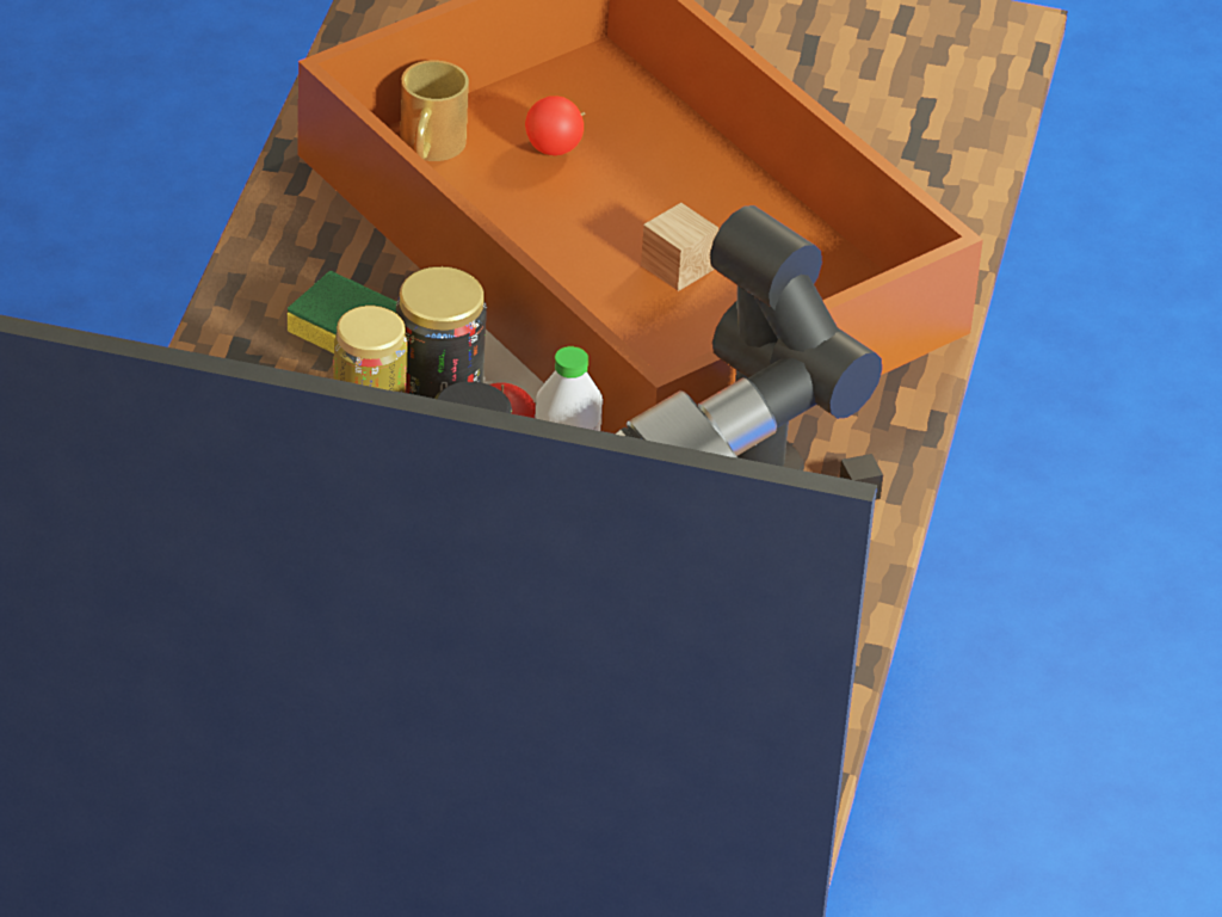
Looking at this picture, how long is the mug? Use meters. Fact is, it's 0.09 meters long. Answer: 0.09 meters
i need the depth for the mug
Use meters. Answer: 4.22 meters
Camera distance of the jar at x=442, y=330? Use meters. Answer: 3.94 meters
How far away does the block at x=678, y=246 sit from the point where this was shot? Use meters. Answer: 4.12 meters
